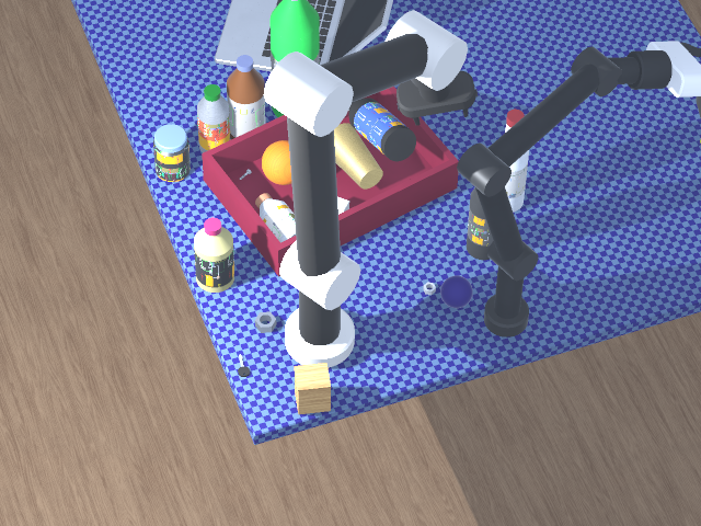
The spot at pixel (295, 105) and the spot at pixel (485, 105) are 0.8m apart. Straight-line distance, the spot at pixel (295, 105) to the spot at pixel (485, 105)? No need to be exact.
0.8m

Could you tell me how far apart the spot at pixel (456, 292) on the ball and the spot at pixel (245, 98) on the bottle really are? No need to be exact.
0.4m

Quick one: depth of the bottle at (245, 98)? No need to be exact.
3.6m

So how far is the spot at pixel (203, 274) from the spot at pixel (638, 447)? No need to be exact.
0.9m

